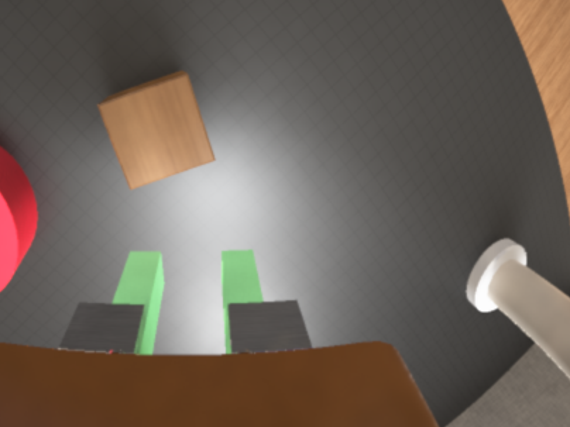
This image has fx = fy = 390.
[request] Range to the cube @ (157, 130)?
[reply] It's about 20 centimeters away.
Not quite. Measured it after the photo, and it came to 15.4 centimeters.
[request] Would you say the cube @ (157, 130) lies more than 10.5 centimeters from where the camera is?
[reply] yes
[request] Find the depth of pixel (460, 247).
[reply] That's 30.1 centimeters.
